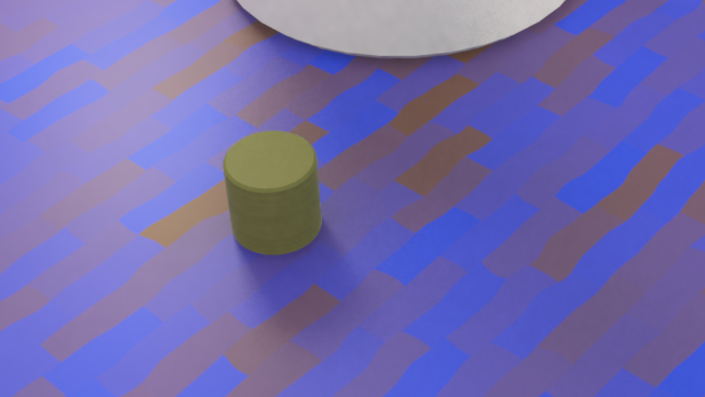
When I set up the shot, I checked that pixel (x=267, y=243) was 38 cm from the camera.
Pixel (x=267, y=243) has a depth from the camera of 38 cm.
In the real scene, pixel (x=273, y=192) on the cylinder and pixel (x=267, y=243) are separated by 2 cm, point to point.
